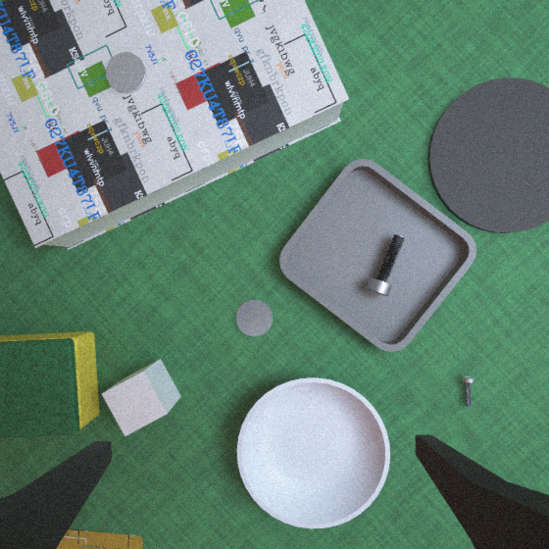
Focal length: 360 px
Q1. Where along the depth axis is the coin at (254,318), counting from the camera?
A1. 0.254m

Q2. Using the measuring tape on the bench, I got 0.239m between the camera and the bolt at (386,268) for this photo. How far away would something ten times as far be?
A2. 2.39m

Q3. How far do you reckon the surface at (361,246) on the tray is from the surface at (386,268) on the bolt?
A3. 0.023m

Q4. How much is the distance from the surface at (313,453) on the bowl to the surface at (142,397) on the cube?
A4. 0.122m

